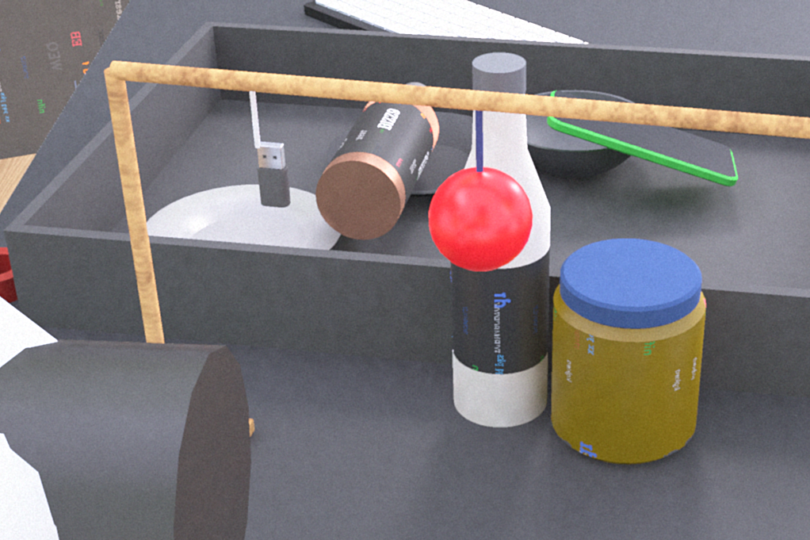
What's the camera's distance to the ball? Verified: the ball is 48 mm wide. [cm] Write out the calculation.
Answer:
Real size ≈ 4.8 cm (as stated)
Endpoints: (444, 255), (517, 182)
Size in pixels = √((517 - 444)² + (255 - 182)²) = 103 px
Focal length ≈ 1420 px
Distance from the camera = focal length × real size / size in pixels = 1420 × 4.8 / 103 = 66.2 cm
